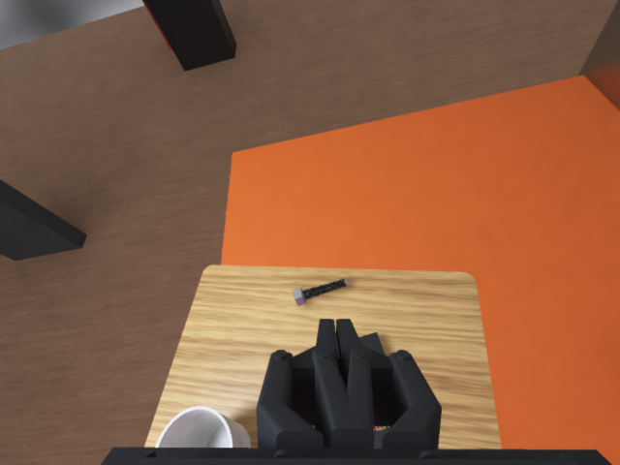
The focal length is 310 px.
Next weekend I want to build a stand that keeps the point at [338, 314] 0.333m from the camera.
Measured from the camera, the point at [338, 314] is 0.448m away.
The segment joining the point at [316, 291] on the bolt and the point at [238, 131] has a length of 1.783m.
